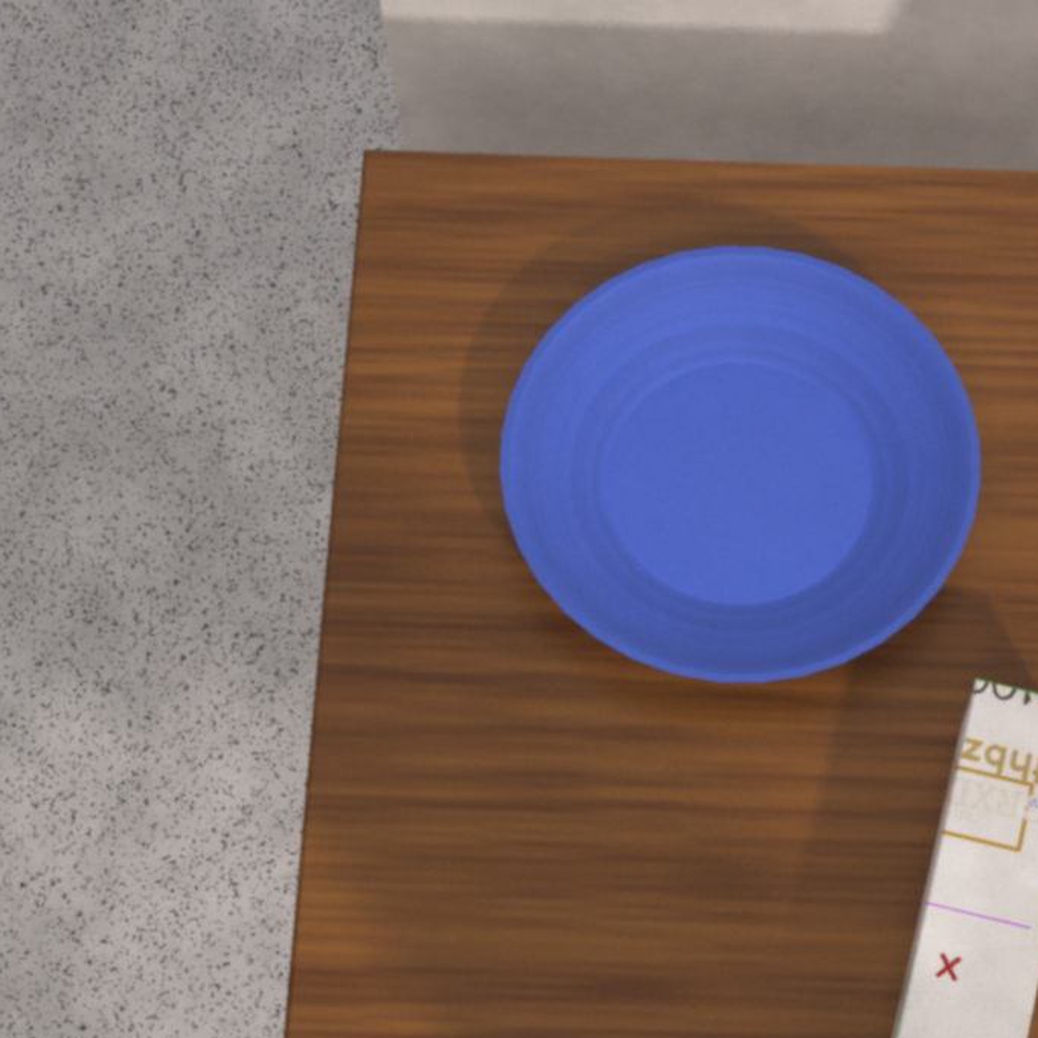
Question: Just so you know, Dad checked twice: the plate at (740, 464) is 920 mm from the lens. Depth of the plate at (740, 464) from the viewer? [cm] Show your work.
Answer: Depth ≈ 92.0 cm (given)
There's nothing to calculate: the depth is 92.0 cm.
